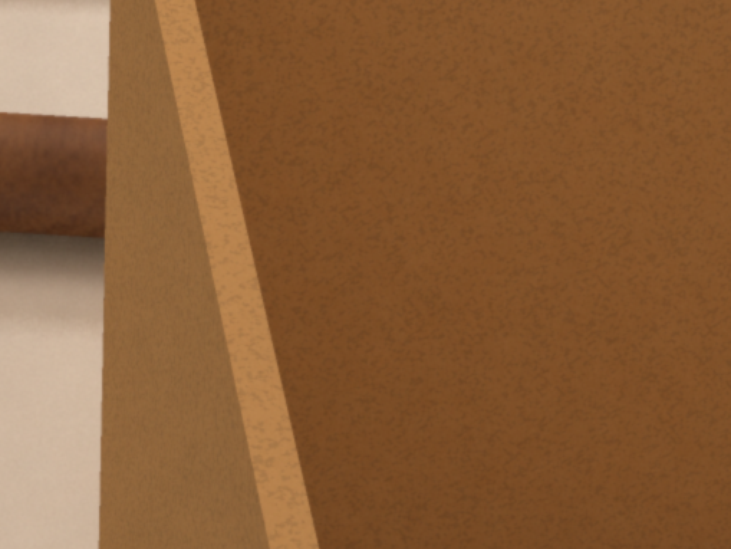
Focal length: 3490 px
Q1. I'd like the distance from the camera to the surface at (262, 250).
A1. approximately 0.579 m

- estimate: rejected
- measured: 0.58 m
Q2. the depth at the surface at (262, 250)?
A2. 0.58 m

